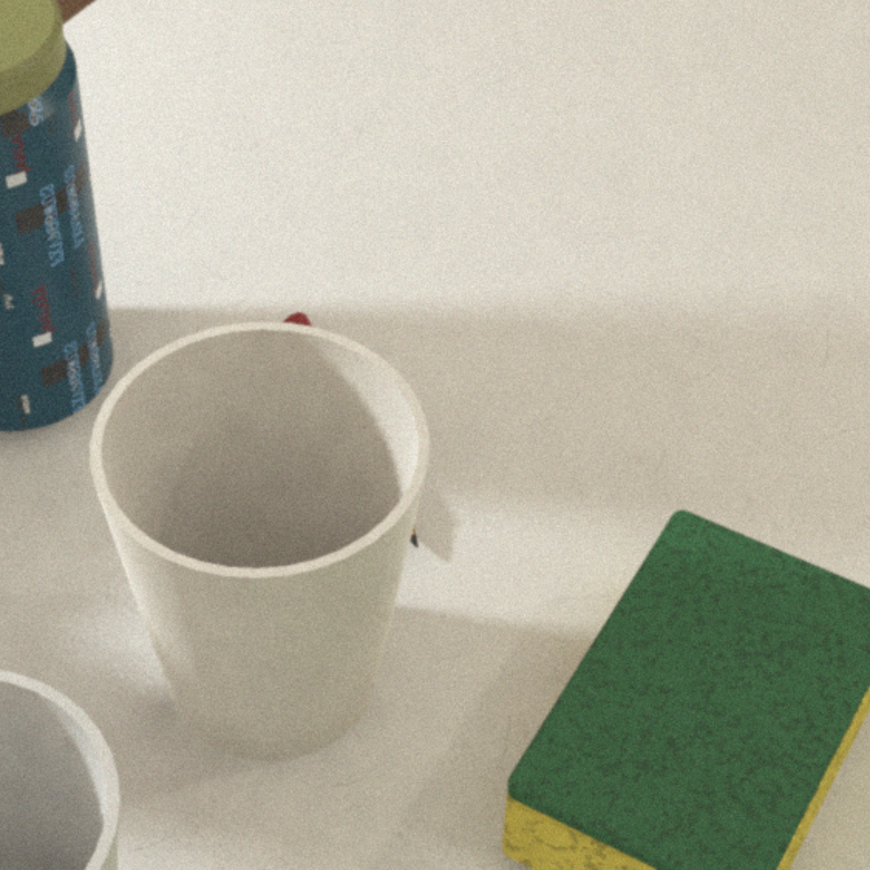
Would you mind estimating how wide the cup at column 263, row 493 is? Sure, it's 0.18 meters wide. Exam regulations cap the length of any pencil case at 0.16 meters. 0.18 meters
